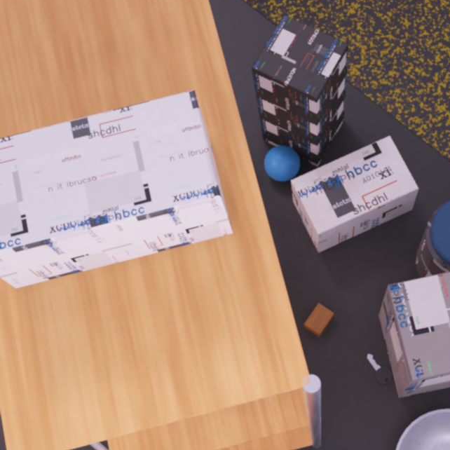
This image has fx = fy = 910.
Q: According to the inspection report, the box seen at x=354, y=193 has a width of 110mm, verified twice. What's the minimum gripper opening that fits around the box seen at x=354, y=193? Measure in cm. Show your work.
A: Real size ≈ 11.0 cm (from the question)
No estimate is needed, so the answer is 11.0 cm.
